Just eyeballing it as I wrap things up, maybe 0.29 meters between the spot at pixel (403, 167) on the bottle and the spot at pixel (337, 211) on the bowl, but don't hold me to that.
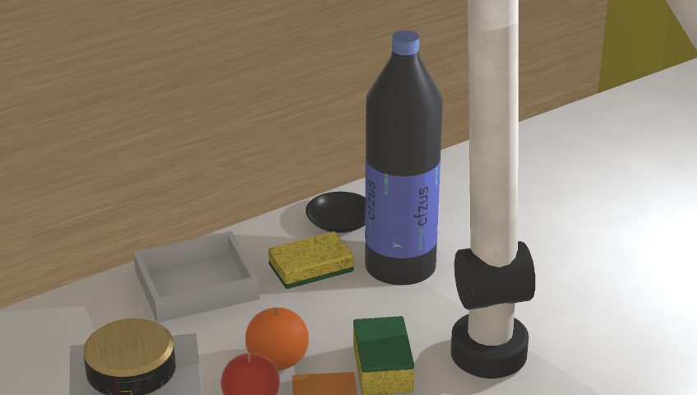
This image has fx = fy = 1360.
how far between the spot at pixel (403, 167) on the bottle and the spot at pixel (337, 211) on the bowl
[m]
0.24 meters
